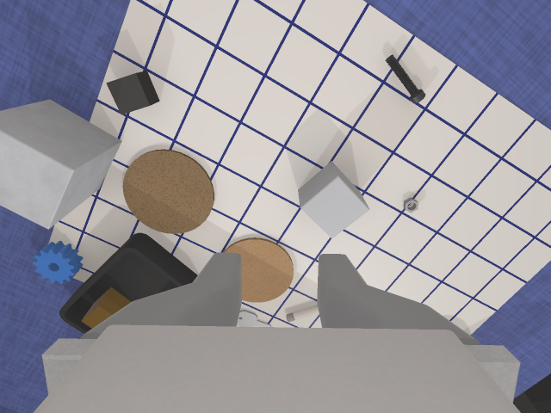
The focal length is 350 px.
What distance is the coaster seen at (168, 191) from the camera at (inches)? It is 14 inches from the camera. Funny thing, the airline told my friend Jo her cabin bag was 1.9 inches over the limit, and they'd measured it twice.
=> 14 inches.
